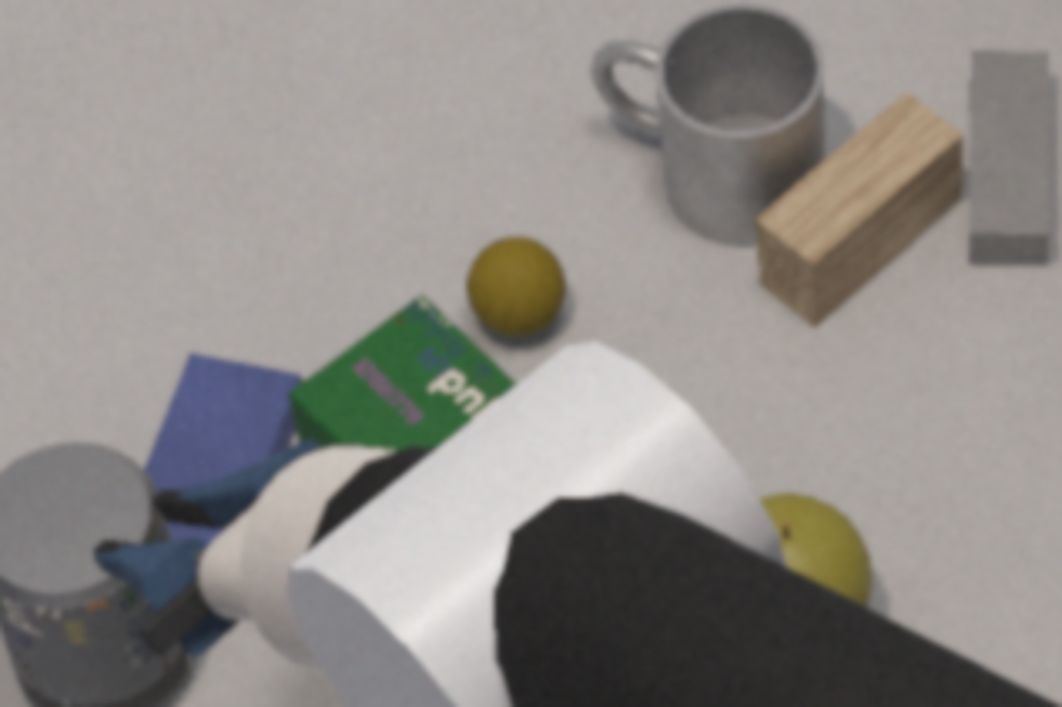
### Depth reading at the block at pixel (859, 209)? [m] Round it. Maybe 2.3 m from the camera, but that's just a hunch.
Around 1.7 m.

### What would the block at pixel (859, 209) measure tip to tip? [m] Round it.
0.1 m or so.

